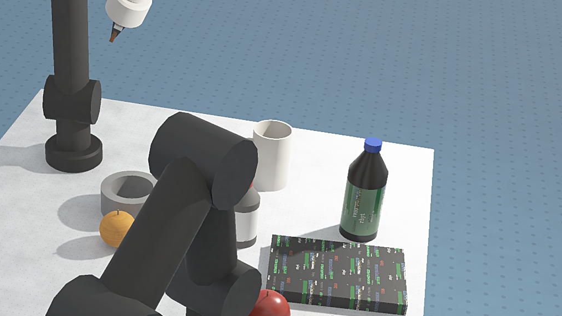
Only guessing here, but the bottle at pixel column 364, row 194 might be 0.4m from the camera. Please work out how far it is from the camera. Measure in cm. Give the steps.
Actual span ~ 19.1 cm
Edges: (356, 242), (374, 137)
Span in the image = sqrt((374 - 356)**2 + (242 - 137)**2) = 107 px
Focal length ~ 990 px
Depth = focal length * actual span / span in the image = 990 * 19.1 / 107 = 176.7 cm
